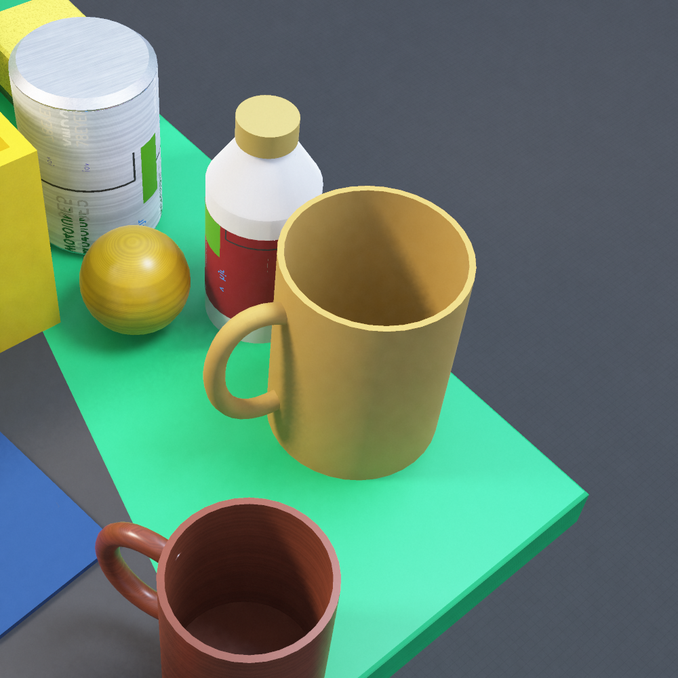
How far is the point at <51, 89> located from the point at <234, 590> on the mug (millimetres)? Approximately 258 millimetres
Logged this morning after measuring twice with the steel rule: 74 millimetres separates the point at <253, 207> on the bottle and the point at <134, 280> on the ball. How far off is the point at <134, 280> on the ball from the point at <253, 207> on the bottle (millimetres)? 74 millimetres
